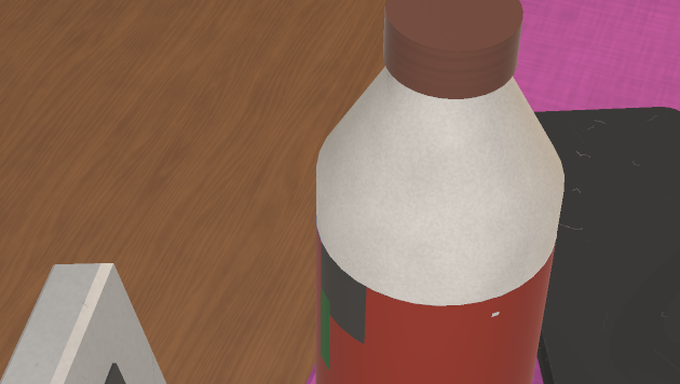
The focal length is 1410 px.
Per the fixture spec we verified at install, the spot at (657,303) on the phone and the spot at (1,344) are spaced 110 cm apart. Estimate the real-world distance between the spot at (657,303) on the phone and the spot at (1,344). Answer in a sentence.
I'll go with the given 110 cm.
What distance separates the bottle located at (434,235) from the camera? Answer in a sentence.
That's 33.5 cm.
